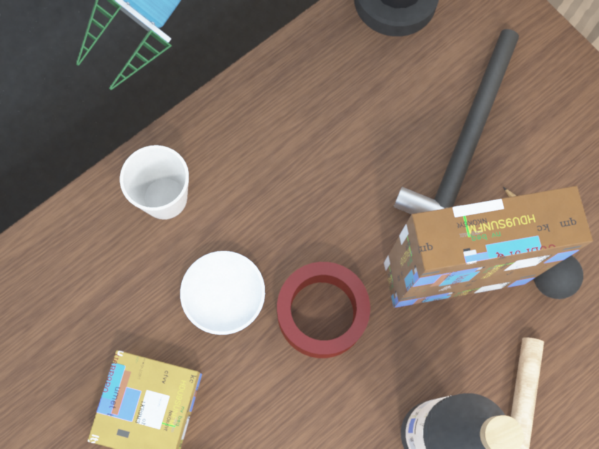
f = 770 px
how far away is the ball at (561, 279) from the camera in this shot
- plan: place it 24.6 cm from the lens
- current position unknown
~88.4 cm
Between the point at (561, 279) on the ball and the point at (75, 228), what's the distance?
~58.4 cm
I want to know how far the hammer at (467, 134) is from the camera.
~96.1 cm
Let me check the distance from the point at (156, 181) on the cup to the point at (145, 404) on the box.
~27.6 cm
